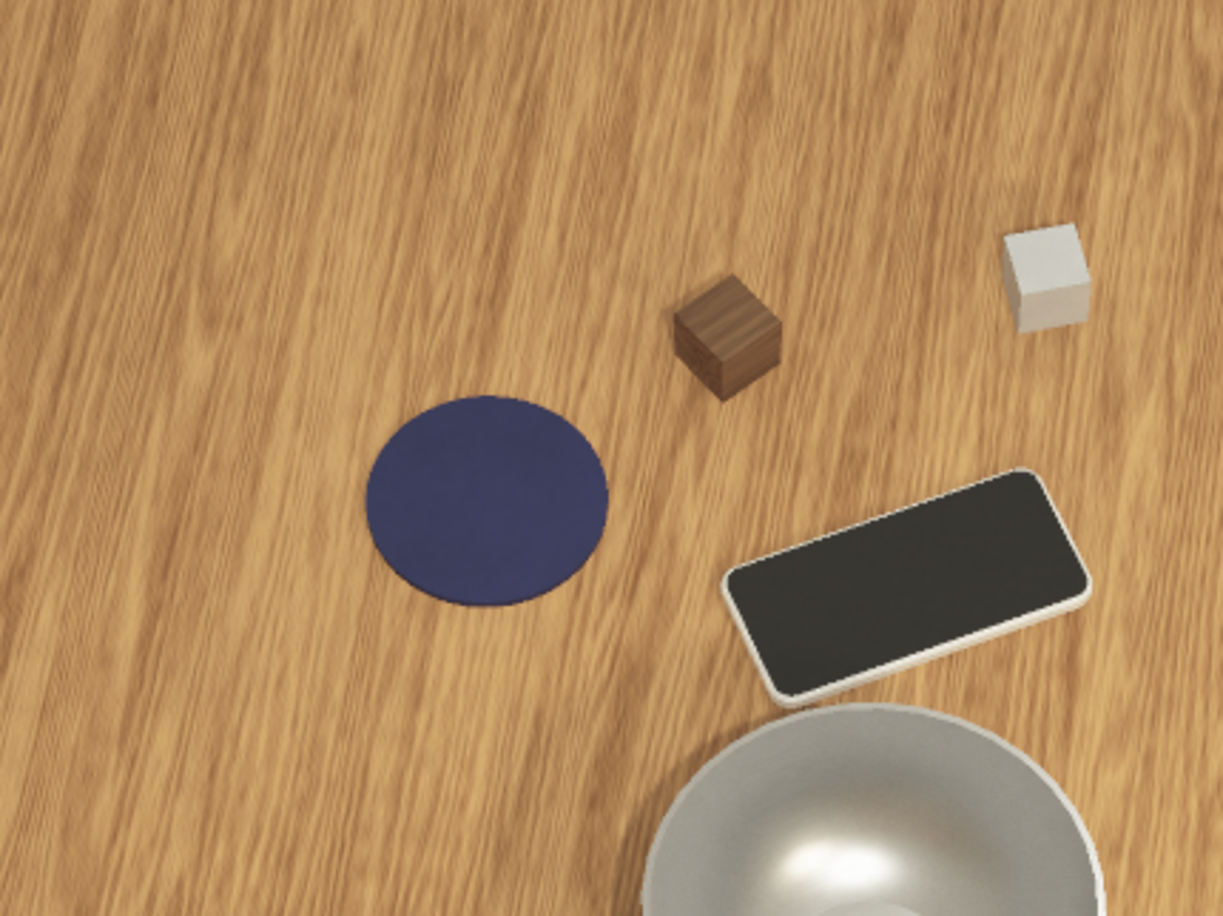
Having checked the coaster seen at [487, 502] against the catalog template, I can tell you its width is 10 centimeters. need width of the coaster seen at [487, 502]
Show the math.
True size: about 10.0 cm (from the question)
No estimate is needed, so the answer is 10.0 cm.
